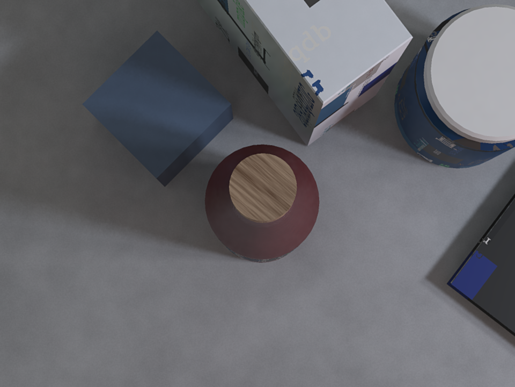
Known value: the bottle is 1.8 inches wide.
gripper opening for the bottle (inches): 1.8
